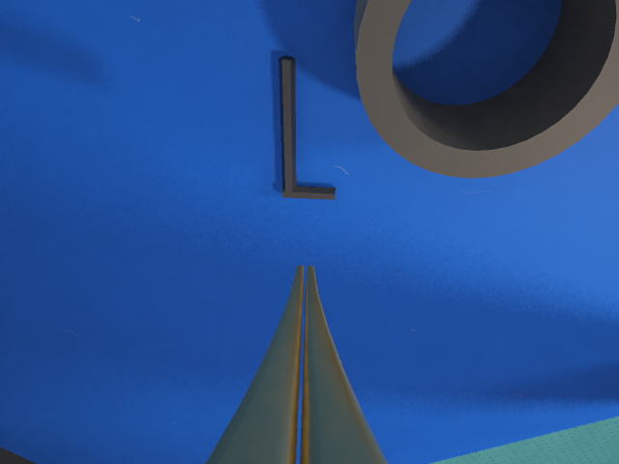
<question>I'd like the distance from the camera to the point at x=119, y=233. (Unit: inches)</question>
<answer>11.3 inches</answer>
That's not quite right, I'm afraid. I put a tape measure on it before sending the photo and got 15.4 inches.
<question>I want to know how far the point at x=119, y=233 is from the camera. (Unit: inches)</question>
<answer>15.4 inches</answer>
